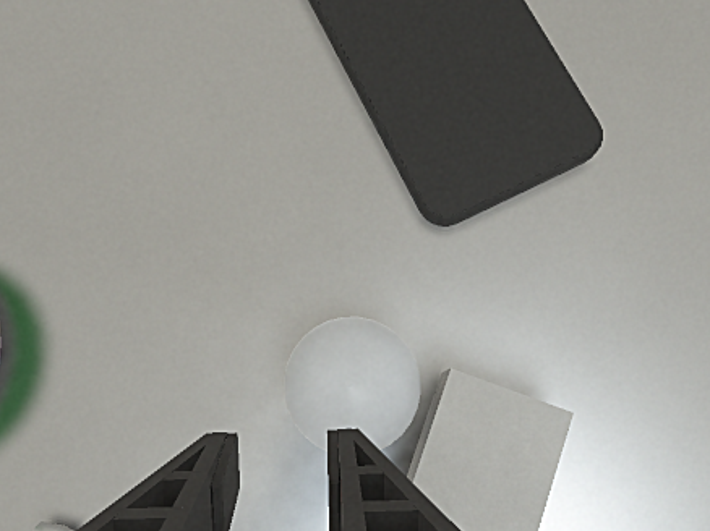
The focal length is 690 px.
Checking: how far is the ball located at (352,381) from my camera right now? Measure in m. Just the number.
0.195
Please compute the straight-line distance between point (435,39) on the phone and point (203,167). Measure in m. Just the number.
0.098
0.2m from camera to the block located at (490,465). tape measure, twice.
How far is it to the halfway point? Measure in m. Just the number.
0.1
